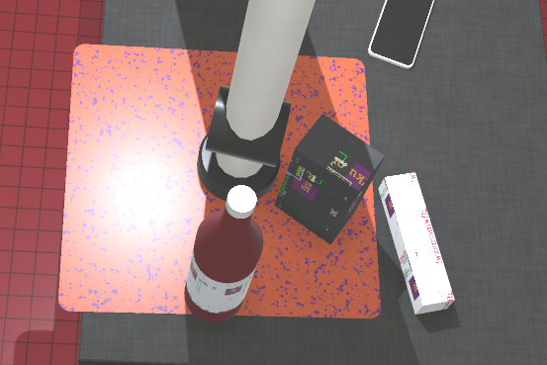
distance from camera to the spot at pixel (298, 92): 150 centimetres
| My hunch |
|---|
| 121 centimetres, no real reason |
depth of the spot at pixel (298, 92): 150 centimetres
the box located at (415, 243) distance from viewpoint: 139 centimetres
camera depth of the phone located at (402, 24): 157 centimetres
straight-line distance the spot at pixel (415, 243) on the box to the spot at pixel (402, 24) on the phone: 36 centimetres
